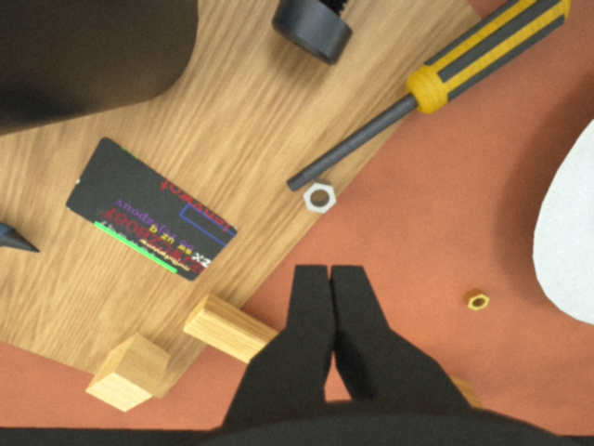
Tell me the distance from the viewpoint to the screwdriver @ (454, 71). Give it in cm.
11.5 cm

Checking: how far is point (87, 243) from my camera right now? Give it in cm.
17.9 cm

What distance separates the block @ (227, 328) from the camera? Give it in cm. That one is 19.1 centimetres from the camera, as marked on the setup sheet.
19.1 cm

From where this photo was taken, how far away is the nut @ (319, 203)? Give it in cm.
16.2 cm

